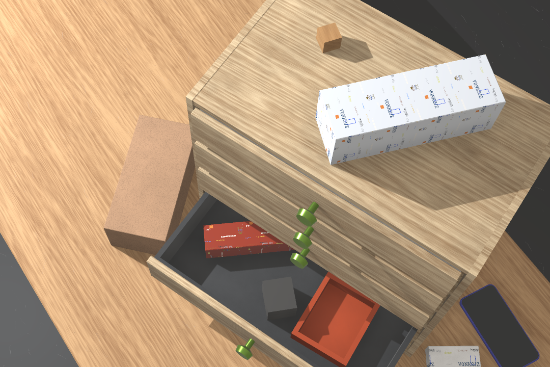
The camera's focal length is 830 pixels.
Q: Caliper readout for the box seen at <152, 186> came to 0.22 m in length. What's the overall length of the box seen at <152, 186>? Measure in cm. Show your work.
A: Actual size = 22.0 cm (as stated)
There's nothing to calculate: the length is 22.0 cm.
